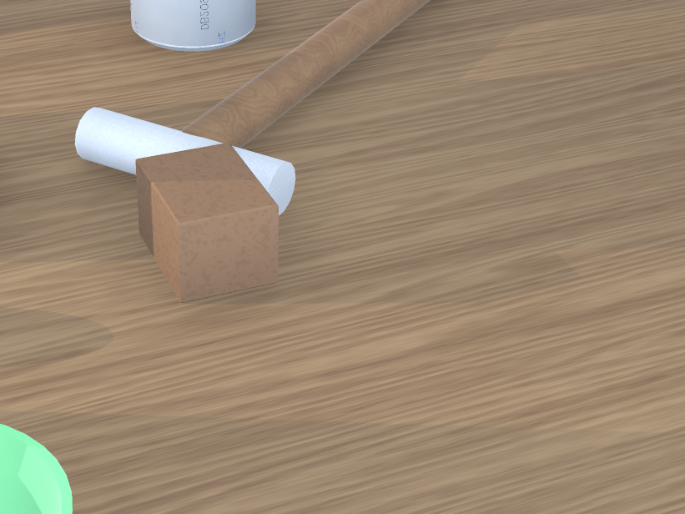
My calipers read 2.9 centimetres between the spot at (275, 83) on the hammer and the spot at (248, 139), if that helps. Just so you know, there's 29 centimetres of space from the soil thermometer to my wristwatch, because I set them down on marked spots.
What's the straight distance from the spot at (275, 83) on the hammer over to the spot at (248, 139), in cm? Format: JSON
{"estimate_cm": 2.9}

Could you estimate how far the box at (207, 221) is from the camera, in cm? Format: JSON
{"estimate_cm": 44.1}

